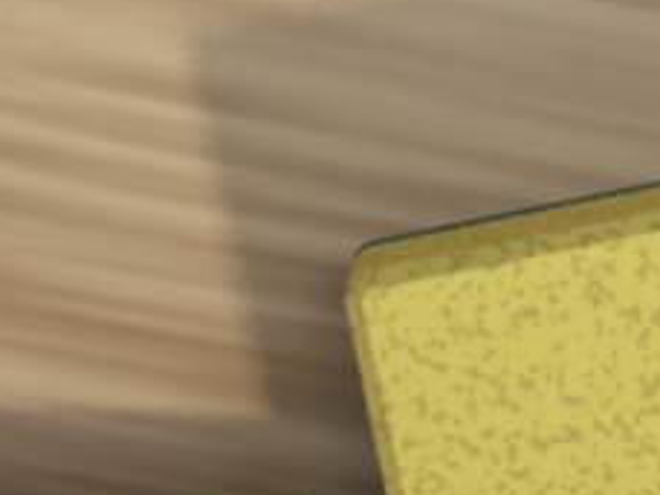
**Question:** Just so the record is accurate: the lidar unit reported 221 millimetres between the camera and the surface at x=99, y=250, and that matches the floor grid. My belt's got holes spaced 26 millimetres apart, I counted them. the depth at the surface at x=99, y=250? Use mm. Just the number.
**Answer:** 221

